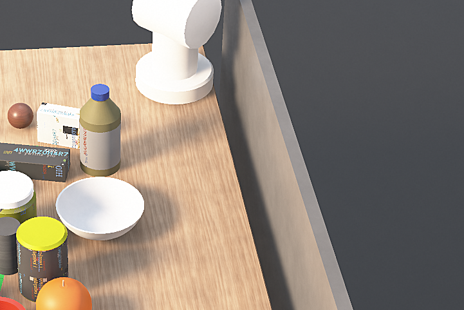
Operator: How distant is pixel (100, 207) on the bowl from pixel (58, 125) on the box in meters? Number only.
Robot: 0.19
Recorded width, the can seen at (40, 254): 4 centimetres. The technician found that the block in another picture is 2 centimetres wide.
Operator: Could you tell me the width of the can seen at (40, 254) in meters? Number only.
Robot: 0.04
